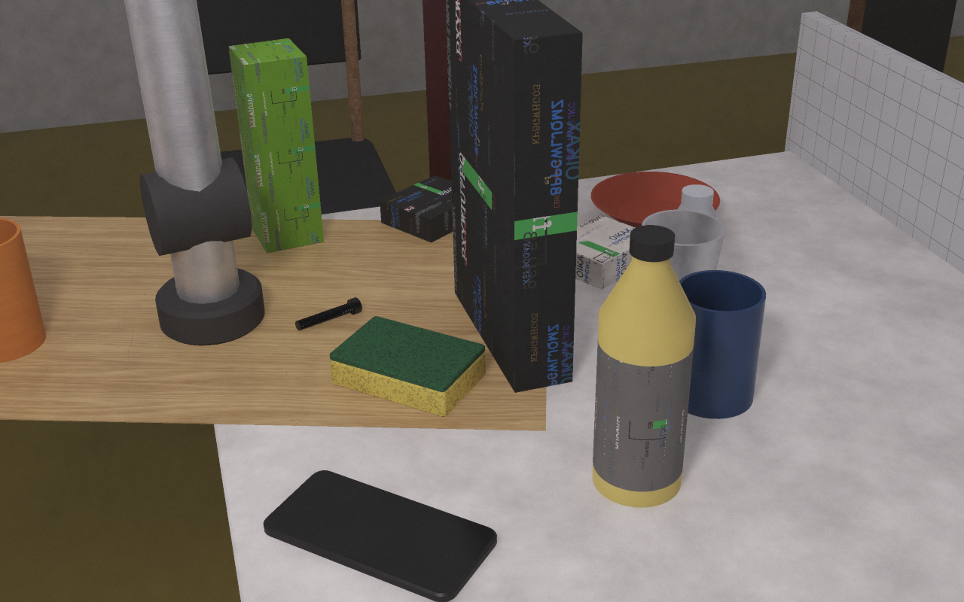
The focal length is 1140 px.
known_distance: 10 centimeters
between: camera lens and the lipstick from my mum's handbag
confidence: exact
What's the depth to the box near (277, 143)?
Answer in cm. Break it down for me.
Physical size ≈ 21.5 cm
Edges: (266, 41), (292, 247)
Size in the image = √((292 − 266)² + (247 − 41)²) = 208 px
Depth = focal length × physical size / size in the image = 1140 × 21.5 / 208 = 117.8 cm
